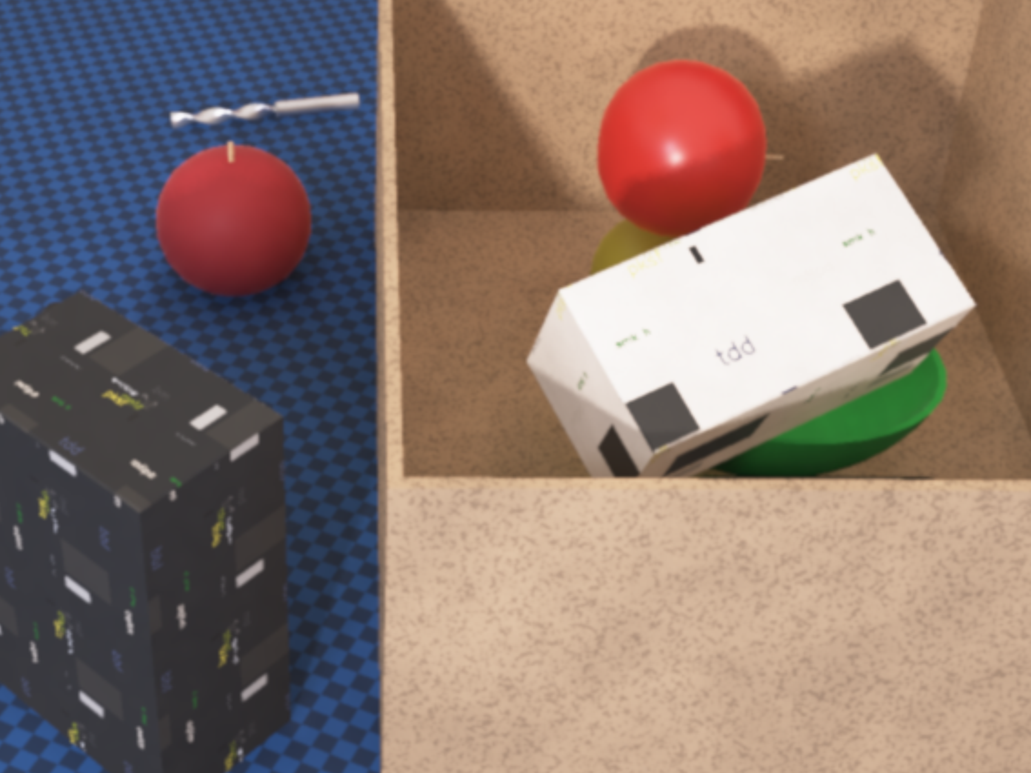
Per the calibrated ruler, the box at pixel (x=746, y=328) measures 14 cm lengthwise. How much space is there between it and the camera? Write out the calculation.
Real span ≈ 14.0 cm, as given
Edge pixels: (557, 415), (932, 238)
Span in pixels = √((932 - 557)² + (415 - 238)²) = 415 px
Focal length ≈ 1890 px
Distance from the camera = focal length · real span / span in pixels = 1890 · 14.0 / 415 = 63.8 cm
